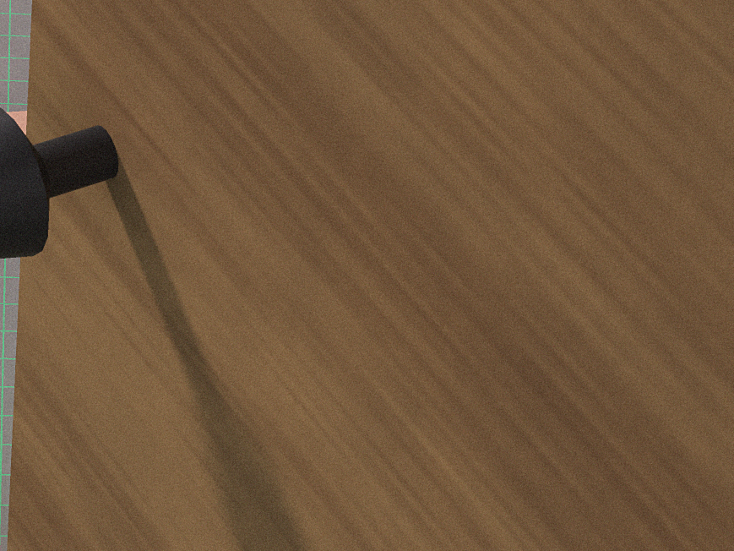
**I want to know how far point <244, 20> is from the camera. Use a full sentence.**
Measured from the camera, point <244, 20> is 0.519 metres away.

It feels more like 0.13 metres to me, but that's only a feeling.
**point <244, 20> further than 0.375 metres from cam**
Yes.

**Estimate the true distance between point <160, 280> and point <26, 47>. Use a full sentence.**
The direct distance between point <160, 280> and point <26, 47> works out to 0.533 metres.

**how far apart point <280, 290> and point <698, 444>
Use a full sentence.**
Going straight from point <280, 290> to point <698, 444> covers 0.115 metres.

